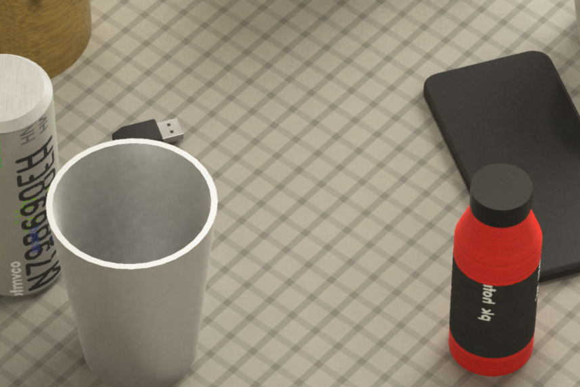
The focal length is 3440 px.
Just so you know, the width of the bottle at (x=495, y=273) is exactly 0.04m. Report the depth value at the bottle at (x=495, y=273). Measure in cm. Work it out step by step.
Actual size = 4.0 cm, as given
Edges: (452, 267), (538, 272)
Size in the image = sqrt((538 - 452)^2 + (272 - 267)^2) = 86 px
Distance from the camera = focal length * actual size / size in the image = 3440 * 4.0 / 86 = 160.0 cm
